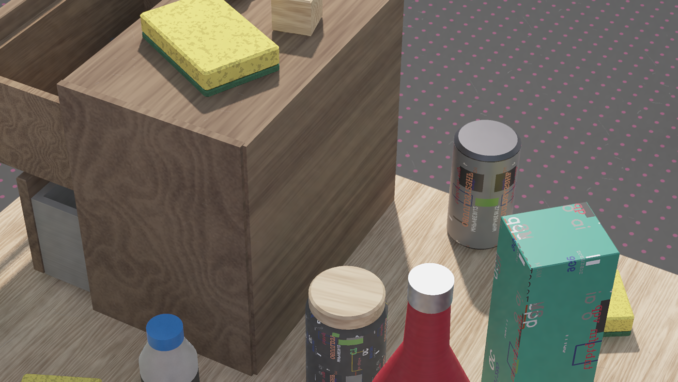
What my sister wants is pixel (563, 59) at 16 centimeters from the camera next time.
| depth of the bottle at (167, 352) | 102.9 centimeters. |
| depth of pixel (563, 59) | 294.1 centimeters. |
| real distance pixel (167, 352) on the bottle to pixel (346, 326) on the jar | 14.8 centimeters. |
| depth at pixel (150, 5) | 133.4 centimeters. |
